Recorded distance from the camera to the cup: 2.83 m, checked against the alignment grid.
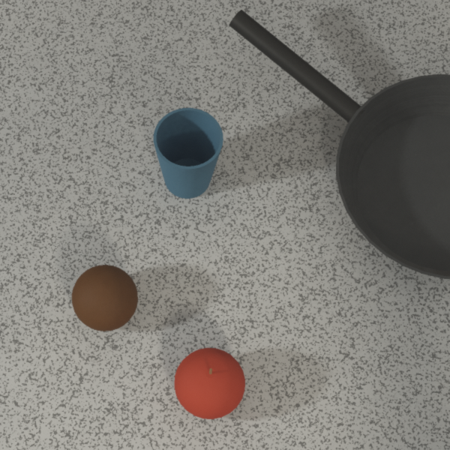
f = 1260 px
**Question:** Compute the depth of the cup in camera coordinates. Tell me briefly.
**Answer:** I'll go with the given 2.83 m.

